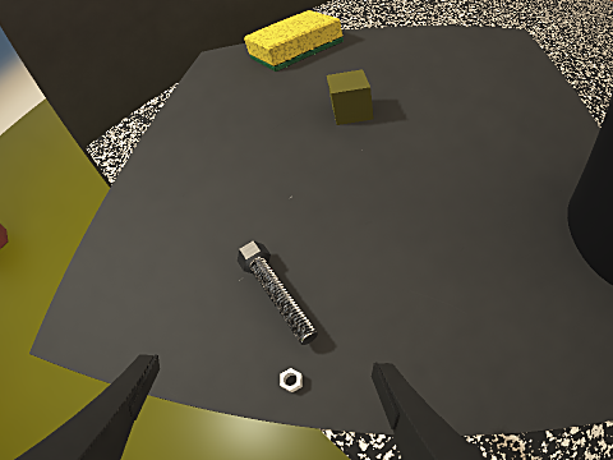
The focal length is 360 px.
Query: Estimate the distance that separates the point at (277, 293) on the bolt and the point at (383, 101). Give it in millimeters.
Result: 191mm
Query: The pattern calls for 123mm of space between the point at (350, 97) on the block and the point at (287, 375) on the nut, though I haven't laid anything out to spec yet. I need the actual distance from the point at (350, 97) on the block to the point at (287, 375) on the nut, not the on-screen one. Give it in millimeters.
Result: 196mm
